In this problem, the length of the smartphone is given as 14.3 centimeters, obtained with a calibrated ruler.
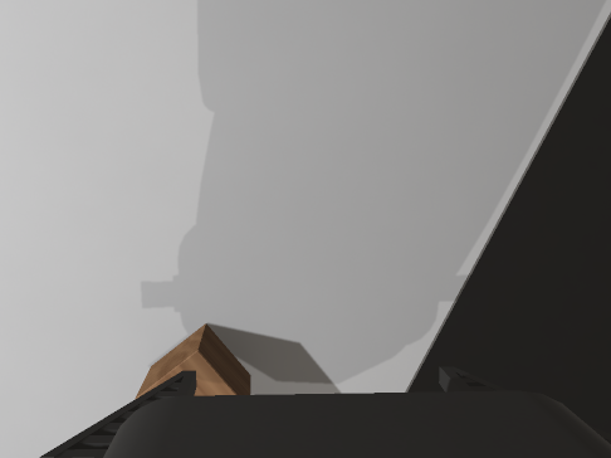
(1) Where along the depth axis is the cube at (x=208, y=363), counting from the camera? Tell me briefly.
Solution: That's 18.7 centimeters.
